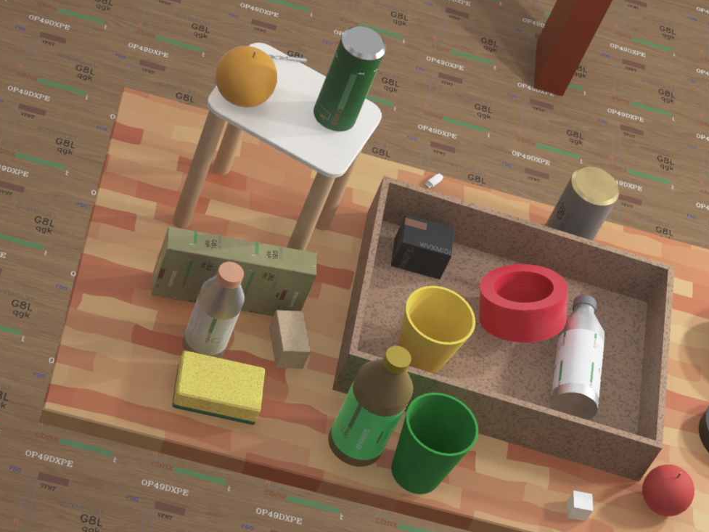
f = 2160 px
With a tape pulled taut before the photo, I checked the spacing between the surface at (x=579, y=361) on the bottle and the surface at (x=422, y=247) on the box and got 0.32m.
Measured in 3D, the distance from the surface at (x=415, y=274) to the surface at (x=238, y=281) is 0.45m.
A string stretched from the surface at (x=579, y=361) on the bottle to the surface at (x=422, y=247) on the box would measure 0.32m.
